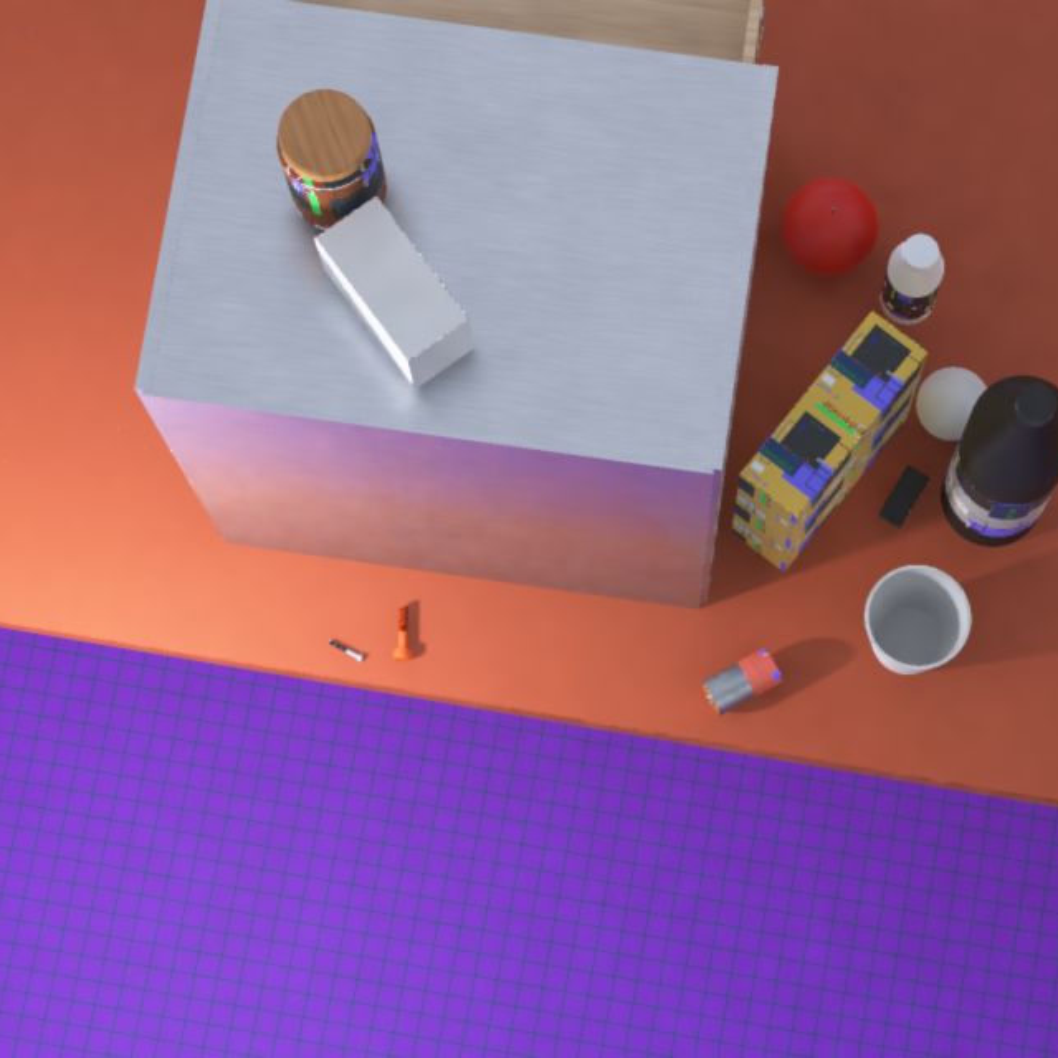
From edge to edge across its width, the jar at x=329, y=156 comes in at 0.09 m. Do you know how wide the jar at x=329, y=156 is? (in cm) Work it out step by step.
True span ≈ 9.0 cm (your figure)
Answer: 9.0 cm
